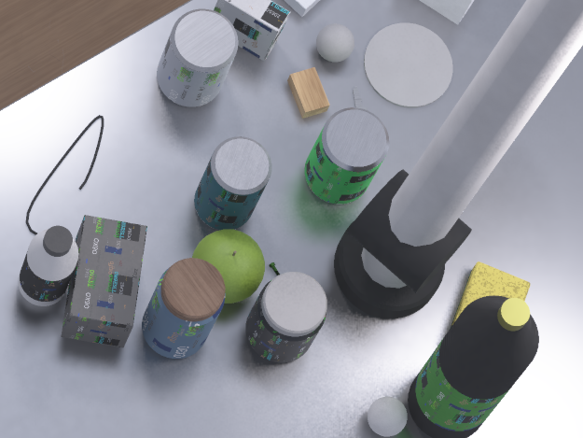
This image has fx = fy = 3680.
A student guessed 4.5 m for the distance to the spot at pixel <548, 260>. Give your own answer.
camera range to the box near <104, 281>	3.9 m
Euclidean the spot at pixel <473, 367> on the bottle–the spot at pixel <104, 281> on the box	0.4 m
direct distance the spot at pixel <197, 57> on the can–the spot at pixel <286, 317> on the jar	0.3 m
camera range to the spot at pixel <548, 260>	4.1 m
